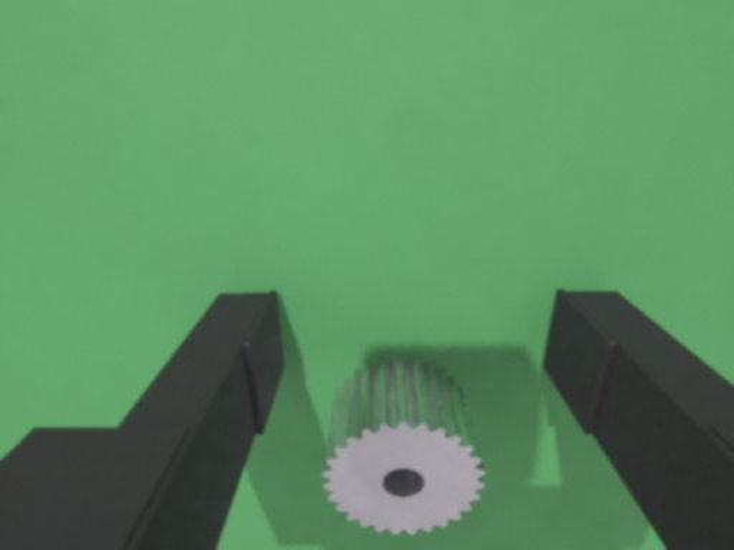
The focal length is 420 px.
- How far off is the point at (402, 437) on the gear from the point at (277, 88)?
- They're about 7.6 cm apart.
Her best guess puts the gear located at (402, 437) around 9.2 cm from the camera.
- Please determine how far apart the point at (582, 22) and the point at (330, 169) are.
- About 5.4 cm.
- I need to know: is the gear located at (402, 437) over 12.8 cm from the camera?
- No
